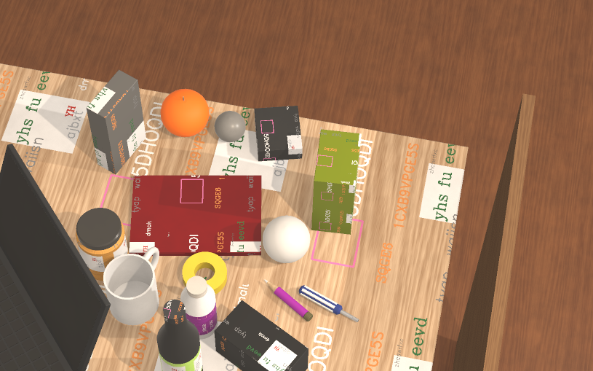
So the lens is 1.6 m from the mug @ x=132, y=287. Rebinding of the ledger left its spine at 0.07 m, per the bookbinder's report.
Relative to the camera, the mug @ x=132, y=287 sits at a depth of 1.6 m.
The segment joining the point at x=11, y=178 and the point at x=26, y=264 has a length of 0.1 m.
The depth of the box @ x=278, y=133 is 1.68 m.
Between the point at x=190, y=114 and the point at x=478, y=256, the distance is 0.77 m.
